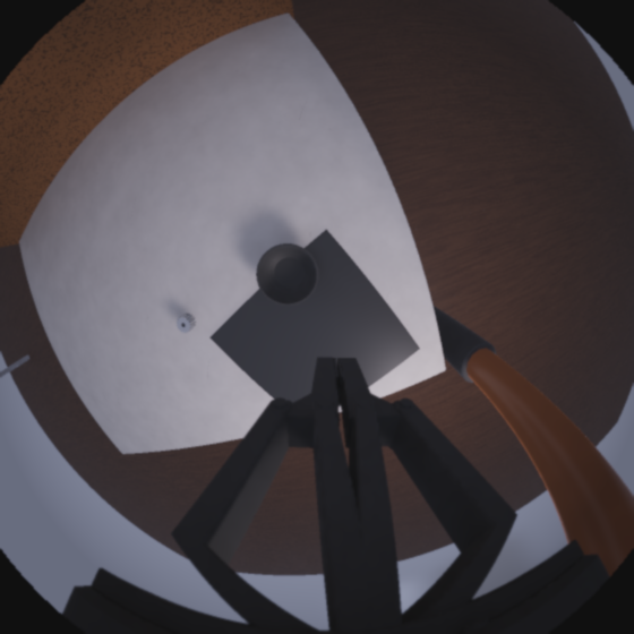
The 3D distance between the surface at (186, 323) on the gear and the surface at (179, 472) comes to 1883 mm.
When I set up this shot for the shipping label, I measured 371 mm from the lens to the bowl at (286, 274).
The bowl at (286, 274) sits 371 mm from the camera.
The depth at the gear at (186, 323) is 379 mm.
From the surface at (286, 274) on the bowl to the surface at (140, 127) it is 433 mm.
